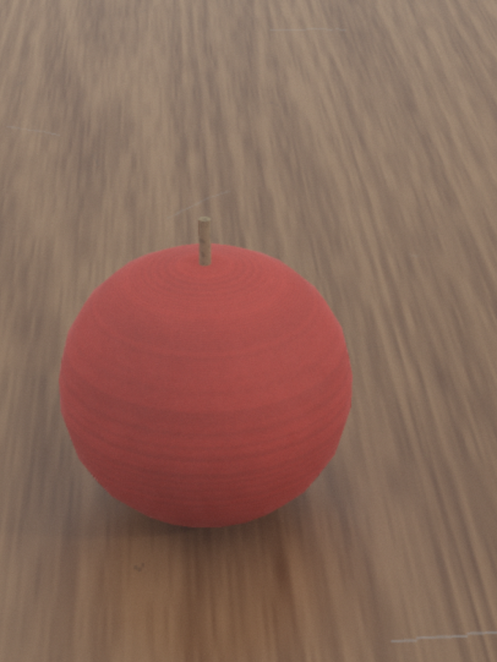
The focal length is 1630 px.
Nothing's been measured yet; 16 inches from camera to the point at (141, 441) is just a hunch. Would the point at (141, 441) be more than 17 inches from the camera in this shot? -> No
